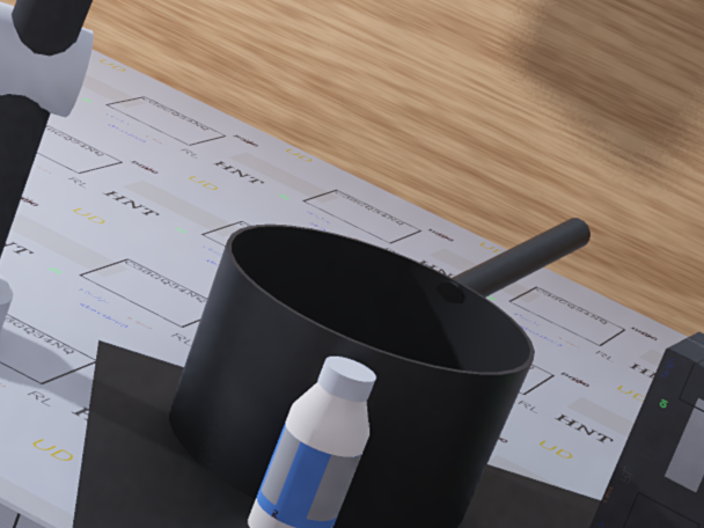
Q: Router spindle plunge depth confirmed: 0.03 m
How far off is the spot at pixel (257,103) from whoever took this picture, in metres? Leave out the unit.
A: 2.26
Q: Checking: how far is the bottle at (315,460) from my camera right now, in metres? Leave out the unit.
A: 1.44
